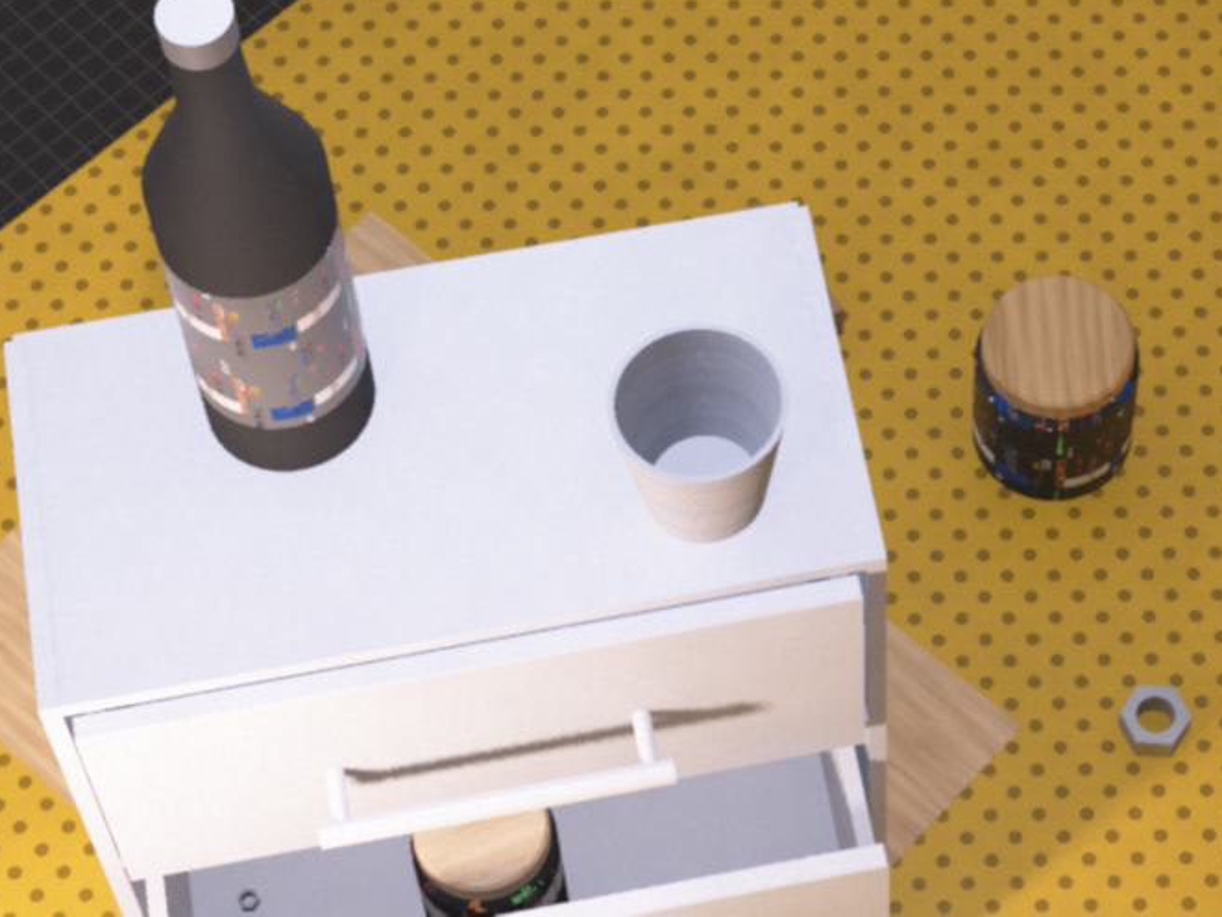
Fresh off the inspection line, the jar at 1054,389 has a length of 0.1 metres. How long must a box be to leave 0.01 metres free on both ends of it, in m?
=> 0.12 metres
